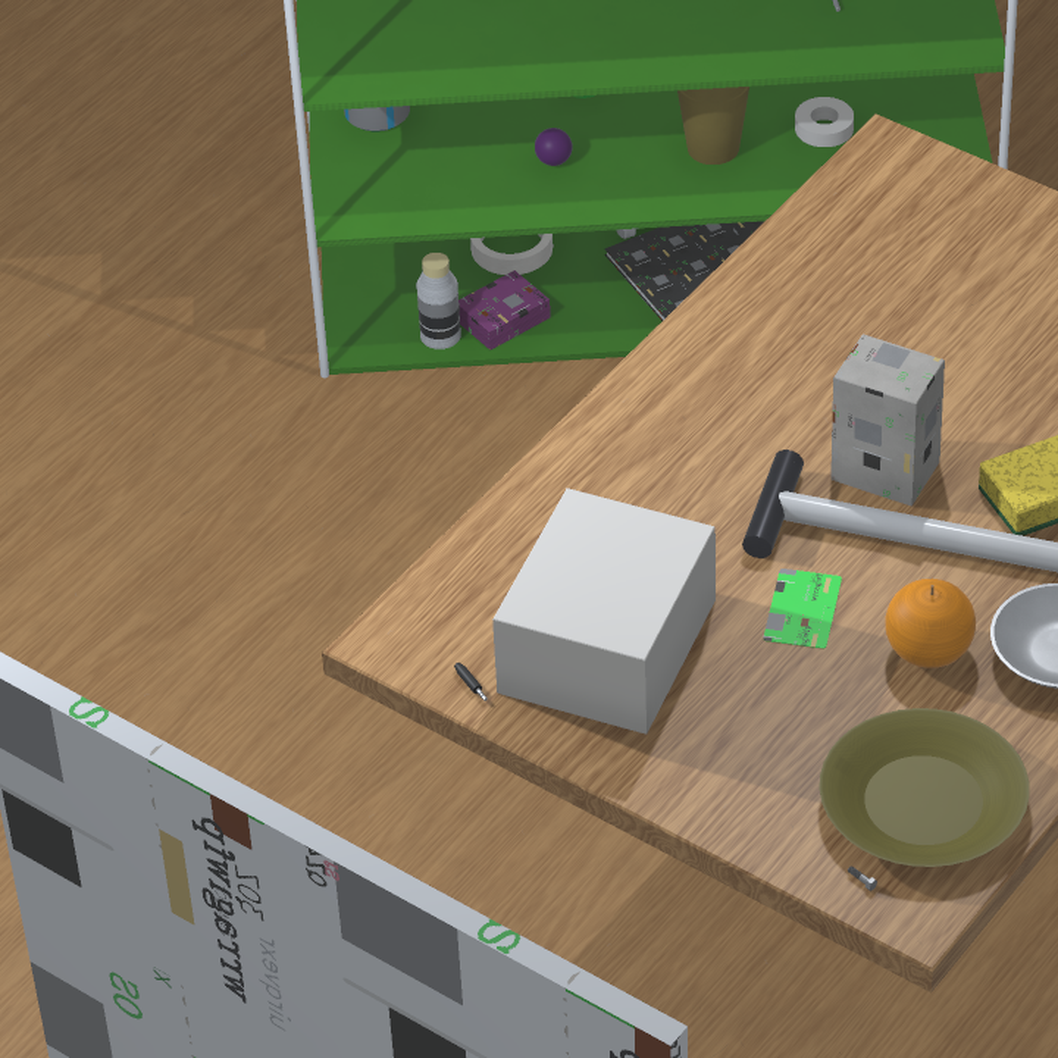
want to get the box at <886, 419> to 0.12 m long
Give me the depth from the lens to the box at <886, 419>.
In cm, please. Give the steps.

Real size: about 13.6 cm
Opposite edges: (883, 495), (890, 344)
Size in pixels = sqrt((890 - 883)^2 + (495 - 344)^2) = 151 px
Focal length: about 4040 px
Distance from the camera = focal length * real size / size in pixels = 4040 * 13.6 / 151 = 363.9 cm
